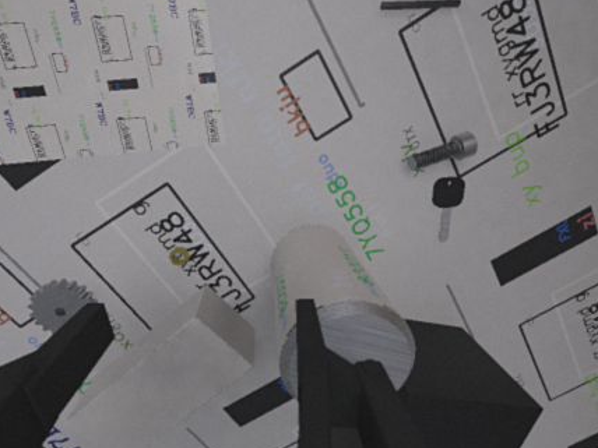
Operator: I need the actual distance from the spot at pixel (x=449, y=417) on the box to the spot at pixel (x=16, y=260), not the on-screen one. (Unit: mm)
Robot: 331 millimeters
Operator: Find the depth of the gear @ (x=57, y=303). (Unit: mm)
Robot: 235 millimeters
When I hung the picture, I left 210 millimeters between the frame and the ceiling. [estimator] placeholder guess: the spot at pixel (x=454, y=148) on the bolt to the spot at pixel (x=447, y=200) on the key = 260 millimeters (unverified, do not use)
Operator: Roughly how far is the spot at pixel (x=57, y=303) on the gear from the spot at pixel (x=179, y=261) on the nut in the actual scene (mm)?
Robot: 98 millimeters
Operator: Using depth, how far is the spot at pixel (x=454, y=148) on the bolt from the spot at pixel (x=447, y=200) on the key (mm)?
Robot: 43 millimeters
